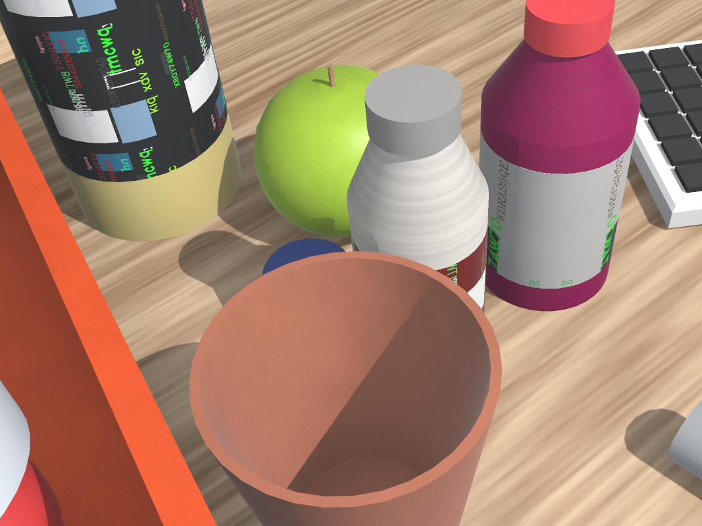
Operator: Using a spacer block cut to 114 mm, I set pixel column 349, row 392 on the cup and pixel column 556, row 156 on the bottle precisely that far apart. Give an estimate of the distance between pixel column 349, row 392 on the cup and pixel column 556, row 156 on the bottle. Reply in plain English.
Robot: The stated value is 114 mm.
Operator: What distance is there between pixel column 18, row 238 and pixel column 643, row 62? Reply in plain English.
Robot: Straight line: 343 mm.
